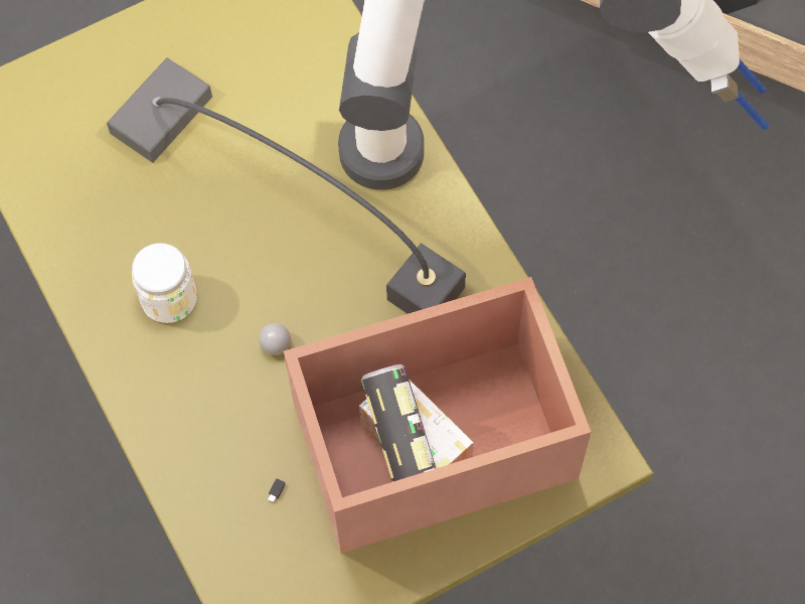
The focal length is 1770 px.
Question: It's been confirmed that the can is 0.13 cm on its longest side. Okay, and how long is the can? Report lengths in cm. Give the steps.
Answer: 0.13 cm can't be right, so I'll go by the picture.
Depth ~ 201.6 cm
Edges: (381, 368), (414, 474)
Span in pixels = sqrt((414 - 381)**2 + (474 - 368)**2) = 111 px
Real span = depth * span in pixels / focal length = 201.6 * 111 / 1770 = 12.6 cm
